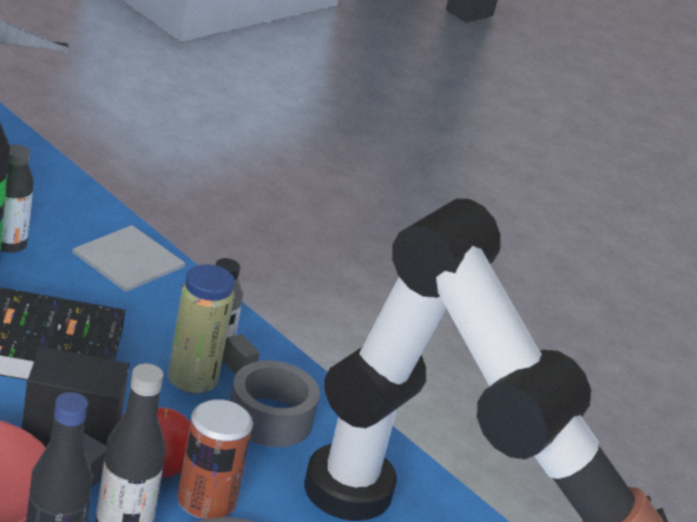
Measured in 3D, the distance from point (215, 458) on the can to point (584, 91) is 2.95 meters.
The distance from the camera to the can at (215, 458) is 1.86 meters.
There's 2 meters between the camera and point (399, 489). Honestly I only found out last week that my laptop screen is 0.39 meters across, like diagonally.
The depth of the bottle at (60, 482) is 1.68 meters.
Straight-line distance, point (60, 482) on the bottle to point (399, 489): 0.46 meters.
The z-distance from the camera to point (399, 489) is 2 meters.
